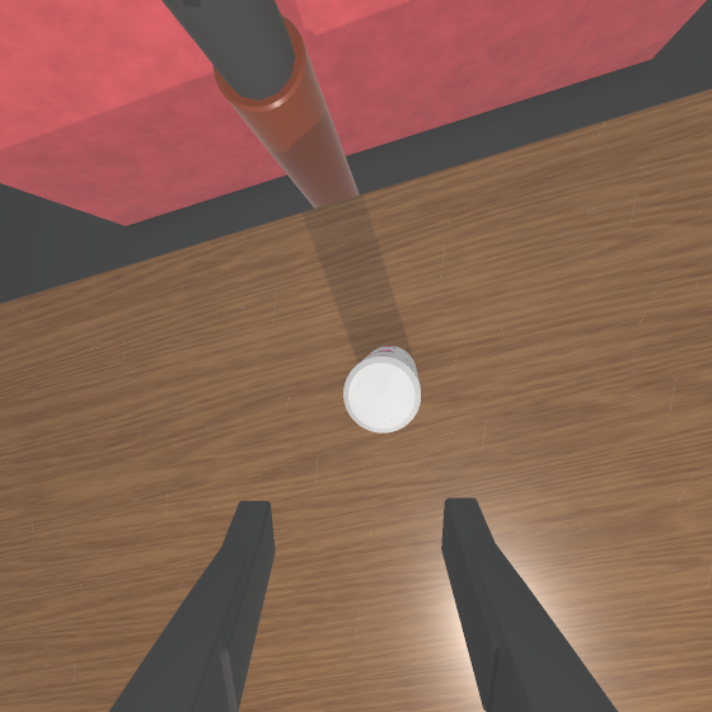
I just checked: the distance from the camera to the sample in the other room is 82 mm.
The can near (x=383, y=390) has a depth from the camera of 274 mm.
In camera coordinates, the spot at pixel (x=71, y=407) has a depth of 453 mm.
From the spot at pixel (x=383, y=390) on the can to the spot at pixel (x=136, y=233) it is 1170 mm.
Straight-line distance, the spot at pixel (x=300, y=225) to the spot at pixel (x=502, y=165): 199 mm.
